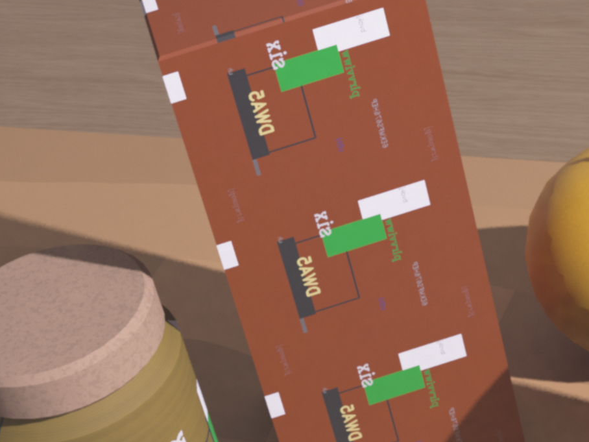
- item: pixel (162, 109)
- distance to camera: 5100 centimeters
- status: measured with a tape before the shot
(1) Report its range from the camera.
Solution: 5100 centimeters can't be right. It looks like about 261.7 centimeters.
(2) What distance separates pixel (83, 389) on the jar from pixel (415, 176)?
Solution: Estimated: 10.2 centimeters.
